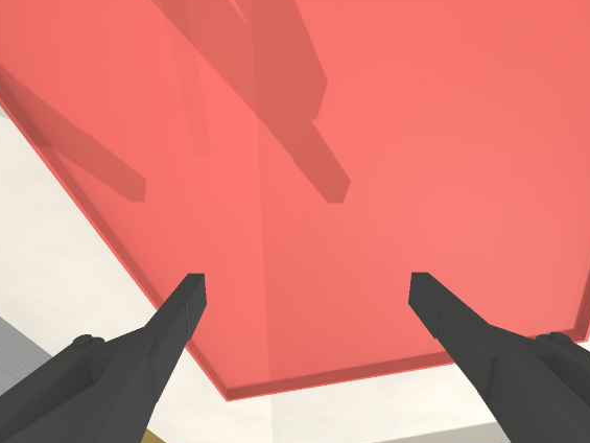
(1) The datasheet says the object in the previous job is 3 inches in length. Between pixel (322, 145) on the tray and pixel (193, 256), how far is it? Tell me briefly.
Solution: roughly 3.9 inches
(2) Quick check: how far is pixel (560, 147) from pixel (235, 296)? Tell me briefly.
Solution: Approximately 7.5 inches.
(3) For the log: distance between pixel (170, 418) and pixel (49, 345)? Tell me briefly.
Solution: Roughly 5.1 inches.
